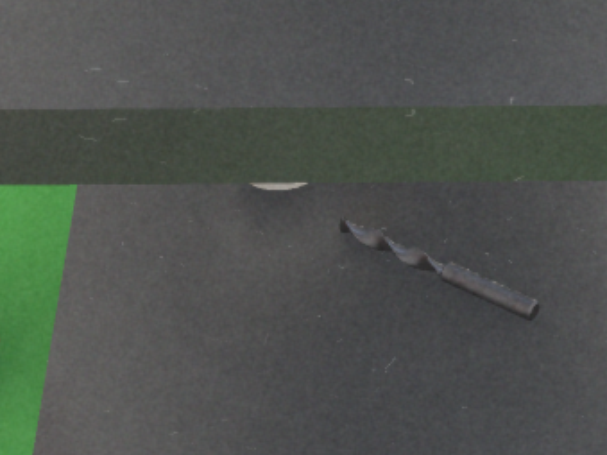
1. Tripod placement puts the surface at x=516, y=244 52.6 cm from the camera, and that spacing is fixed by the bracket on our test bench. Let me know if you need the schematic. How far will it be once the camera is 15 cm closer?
That comes to 37.6 cm.
